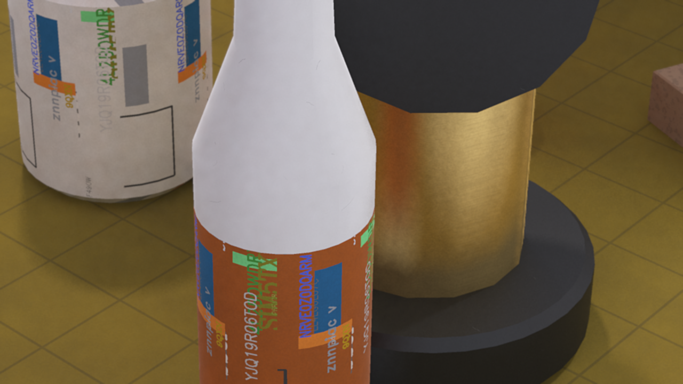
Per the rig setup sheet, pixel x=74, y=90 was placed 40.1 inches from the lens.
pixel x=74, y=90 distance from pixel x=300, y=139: 11.9 inches.
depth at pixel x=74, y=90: 40.1 inches.
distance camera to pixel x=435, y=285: 36 inches.
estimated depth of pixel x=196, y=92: 41.3 inches.
